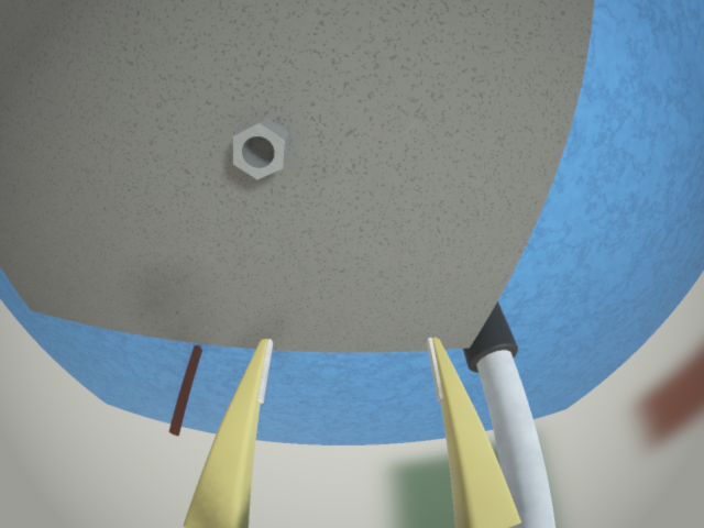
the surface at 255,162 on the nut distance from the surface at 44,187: 307 mm
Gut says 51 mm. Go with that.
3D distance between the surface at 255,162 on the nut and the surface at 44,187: 307 mm
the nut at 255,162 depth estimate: 199 mm
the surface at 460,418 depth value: 101 mm
